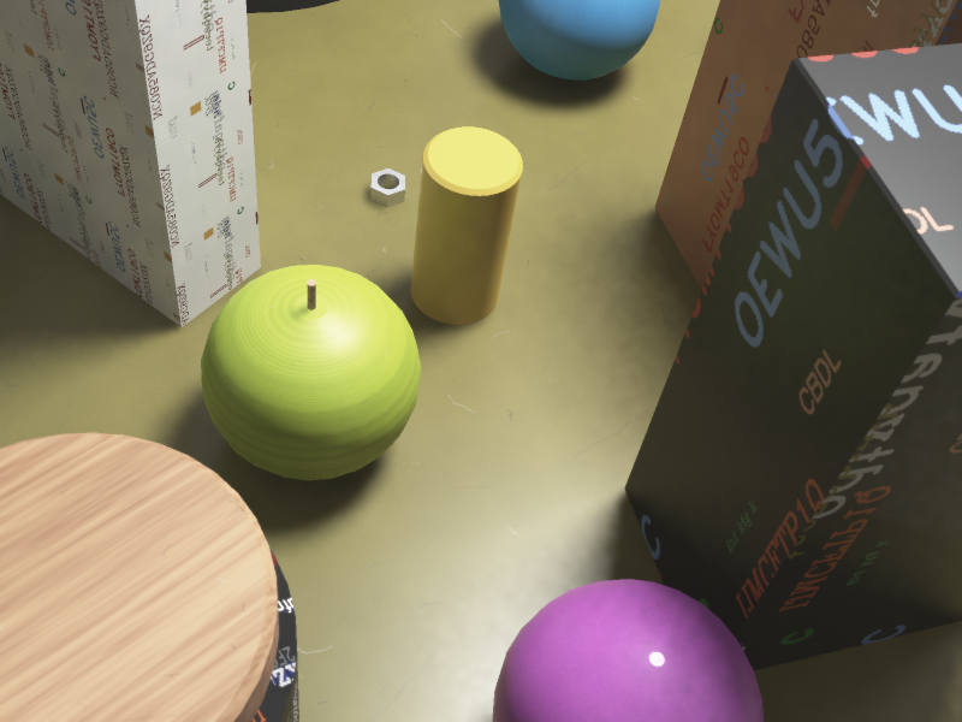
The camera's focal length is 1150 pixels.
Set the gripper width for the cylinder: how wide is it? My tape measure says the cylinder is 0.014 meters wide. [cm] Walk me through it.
True size = 1.4 cm (as stated)
So the width is 1.4 cm.
